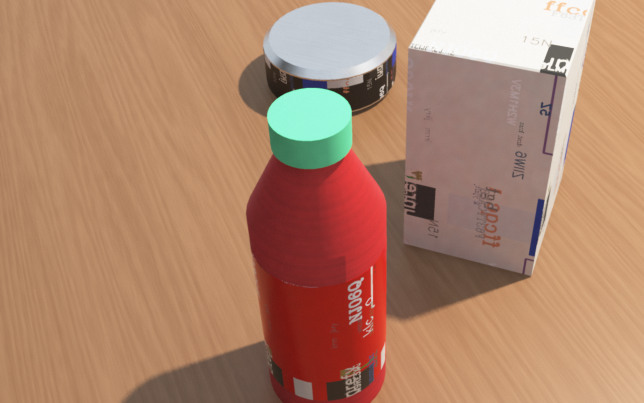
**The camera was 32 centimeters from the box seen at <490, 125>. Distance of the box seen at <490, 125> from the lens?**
32 centimeters

